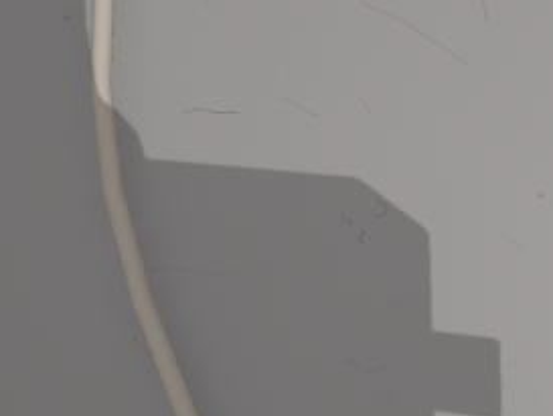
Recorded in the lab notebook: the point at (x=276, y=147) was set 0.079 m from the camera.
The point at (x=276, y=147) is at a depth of 0.079 m.
